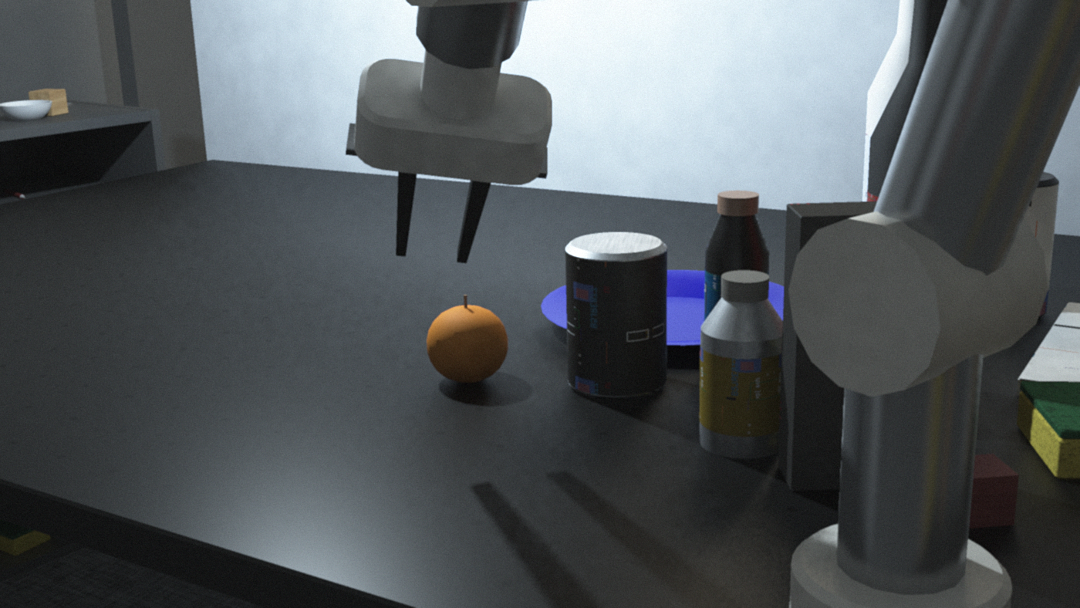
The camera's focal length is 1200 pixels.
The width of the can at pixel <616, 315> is 7 centimetres.
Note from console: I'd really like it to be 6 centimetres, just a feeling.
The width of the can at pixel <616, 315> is 7 centimetres.
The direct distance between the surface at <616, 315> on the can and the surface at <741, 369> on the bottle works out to 13 centimetres.
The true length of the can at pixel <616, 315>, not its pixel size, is 12 centimetres.
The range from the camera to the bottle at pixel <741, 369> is 75 centimetres.
